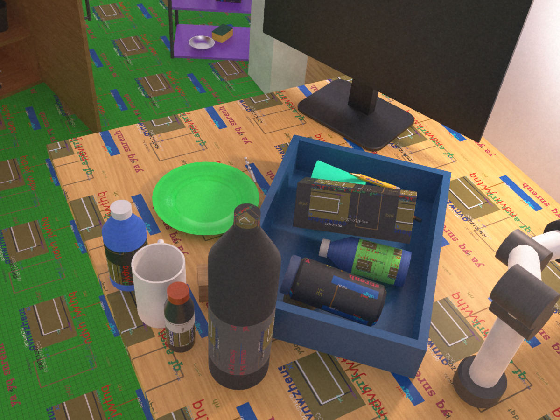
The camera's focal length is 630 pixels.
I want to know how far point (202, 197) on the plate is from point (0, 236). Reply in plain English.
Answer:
Around 100.7 cm, point to point.
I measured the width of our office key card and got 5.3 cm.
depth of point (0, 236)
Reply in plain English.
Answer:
Point (0, 236) sits about 187.4 cm away.
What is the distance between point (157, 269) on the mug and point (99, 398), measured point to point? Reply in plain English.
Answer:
It comes to 72.5 cm.
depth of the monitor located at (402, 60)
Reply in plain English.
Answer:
Looks like 121.9 cm.
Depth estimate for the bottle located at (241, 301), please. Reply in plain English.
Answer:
It's about 74 cm away.
